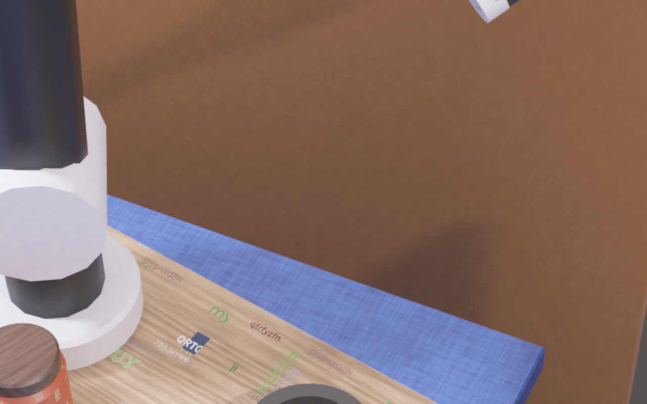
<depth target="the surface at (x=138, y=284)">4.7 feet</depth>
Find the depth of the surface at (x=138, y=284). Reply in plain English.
It's 4.7 feet, as stated.
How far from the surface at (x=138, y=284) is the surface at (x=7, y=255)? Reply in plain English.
It comes to 0.5 feet.
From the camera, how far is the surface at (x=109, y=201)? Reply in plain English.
It's 5.1 feet away.
